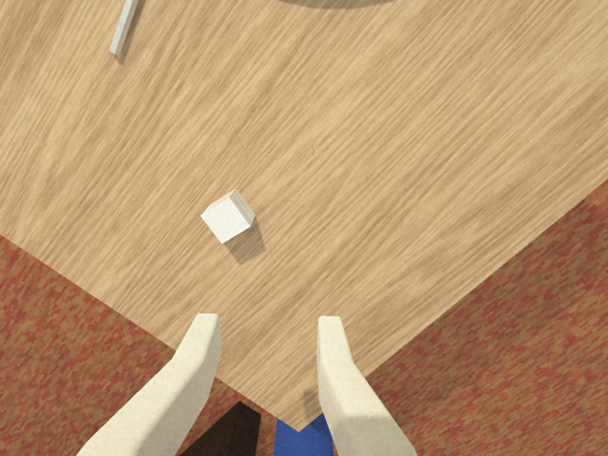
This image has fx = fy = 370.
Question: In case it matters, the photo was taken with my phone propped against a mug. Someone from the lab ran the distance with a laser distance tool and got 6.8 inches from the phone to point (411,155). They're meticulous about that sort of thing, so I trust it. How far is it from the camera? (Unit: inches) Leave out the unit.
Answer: 6.8

